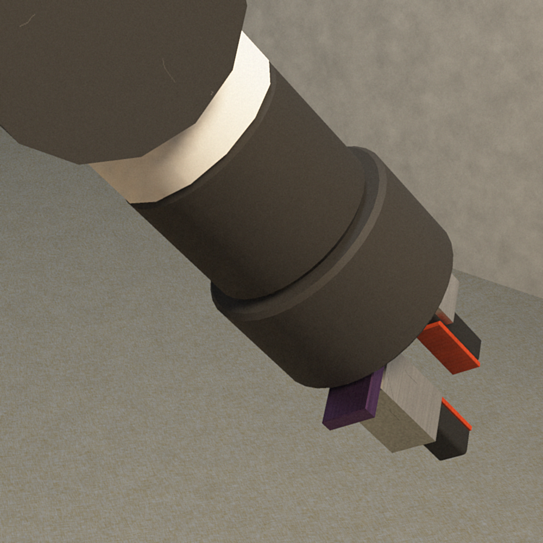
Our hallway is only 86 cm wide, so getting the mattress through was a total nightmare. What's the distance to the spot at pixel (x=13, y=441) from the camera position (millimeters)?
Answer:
2348 mm
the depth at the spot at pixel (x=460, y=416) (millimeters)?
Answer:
563 mm
